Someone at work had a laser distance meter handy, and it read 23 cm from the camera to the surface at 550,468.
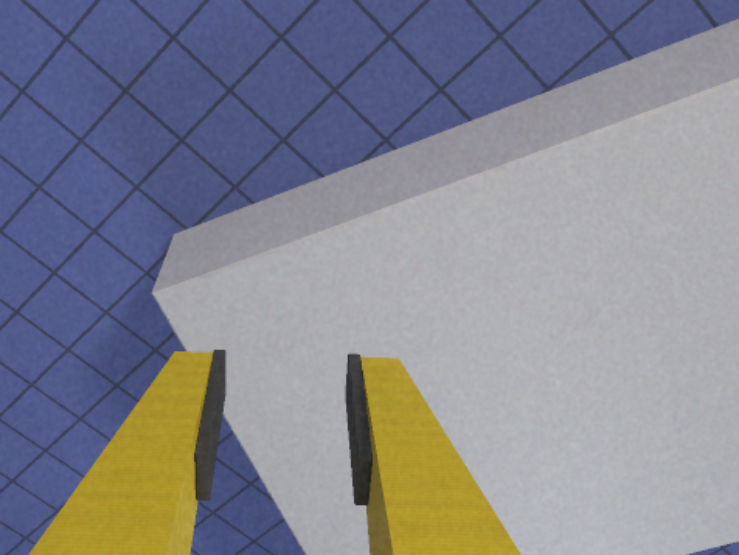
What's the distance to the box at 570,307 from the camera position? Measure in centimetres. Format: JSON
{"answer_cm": 20.3}
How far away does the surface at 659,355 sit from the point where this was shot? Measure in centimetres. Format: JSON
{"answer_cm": 21.2}
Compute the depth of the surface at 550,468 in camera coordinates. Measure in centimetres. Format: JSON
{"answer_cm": 23}
